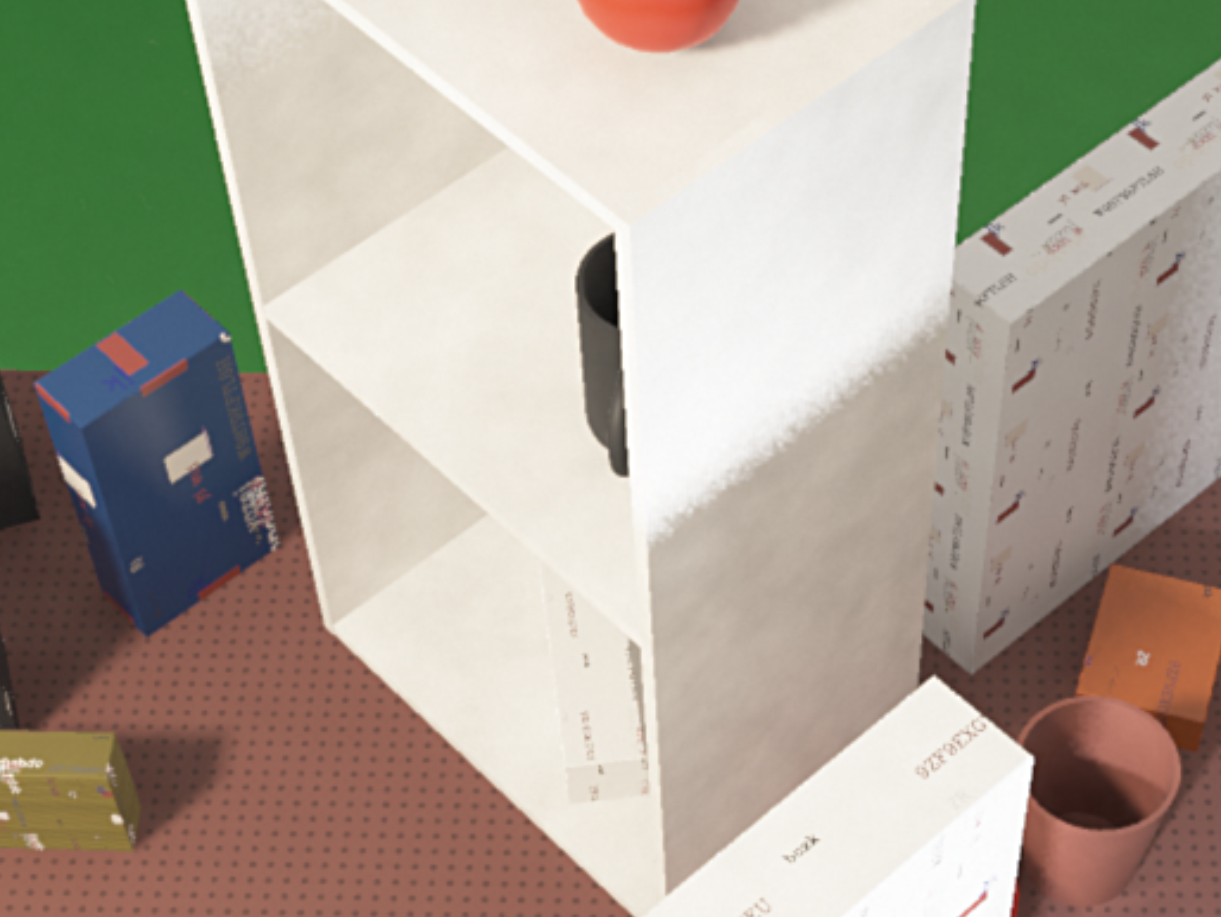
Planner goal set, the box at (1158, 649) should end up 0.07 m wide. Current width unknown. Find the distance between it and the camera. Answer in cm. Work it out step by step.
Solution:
Real size: about 6.8 cm
Edges: (1091, 641), (1215, 672)
Size in the image = sqrt((1215 - 1091)^2 + (672 - 641)^2) = 128 px
Focal length: about 2760 px
Depth = focal length * real size / size in the image = 2760 * 6.8 / 128 = 146.6 cm
